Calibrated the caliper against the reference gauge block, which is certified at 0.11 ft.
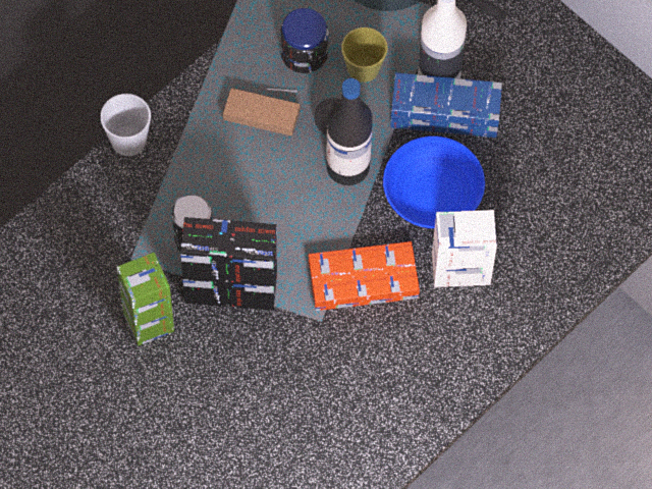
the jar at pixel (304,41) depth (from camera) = 16 ft.
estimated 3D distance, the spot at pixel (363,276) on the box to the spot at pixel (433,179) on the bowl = 0.8 ft.
